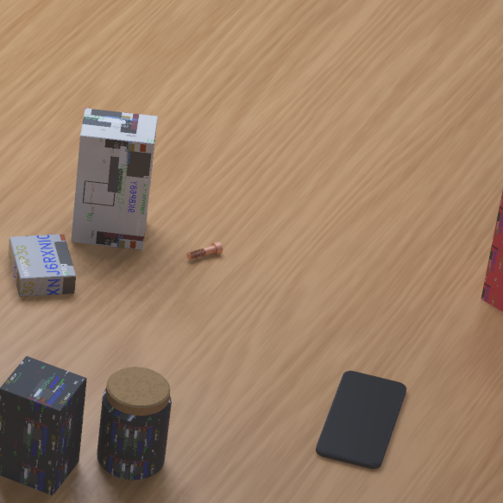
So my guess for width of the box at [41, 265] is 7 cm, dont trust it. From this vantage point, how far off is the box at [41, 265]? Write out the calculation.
Physical span: about 7.5 cm
Opposite edges: (11, 267), (71, 263)
Span in pixels = sqrt((71 - 11)^2 + (267 - 263)^2) = 60 px
Focal length: about 2910 px
Depth = focal length * physical span / span in pixels = 2910 * 7.5 / 60 = 363.8 cm
